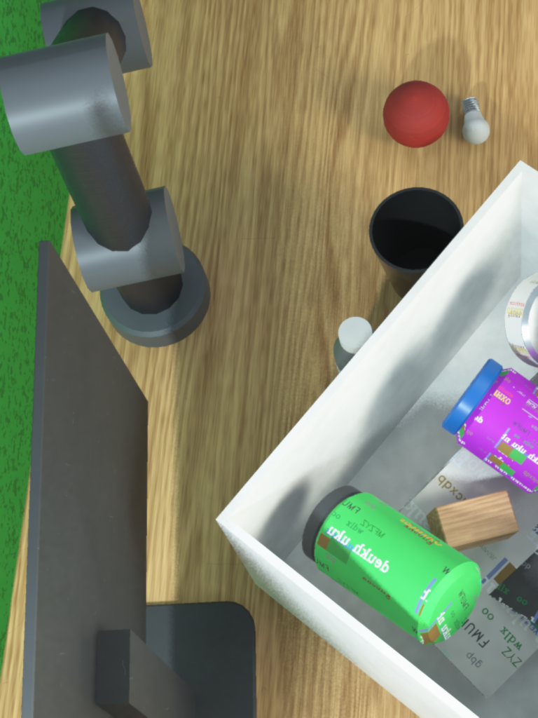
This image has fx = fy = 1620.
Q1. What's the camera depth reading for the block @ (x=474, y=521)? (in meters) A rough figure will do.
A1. about 1.36 m

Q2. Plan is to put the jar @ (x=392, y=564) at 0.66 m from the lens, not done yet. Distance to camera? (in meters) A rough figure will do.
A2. about 1.3 m

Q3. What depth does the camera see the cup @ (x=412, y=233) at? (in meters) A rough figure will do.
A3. about 1.57 m

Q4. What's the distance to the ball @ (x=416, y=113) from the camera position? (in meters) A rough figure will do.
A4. about 1.59 m

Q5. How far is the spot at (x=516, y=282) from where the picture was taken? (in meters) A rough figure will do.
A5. about 1.57 m

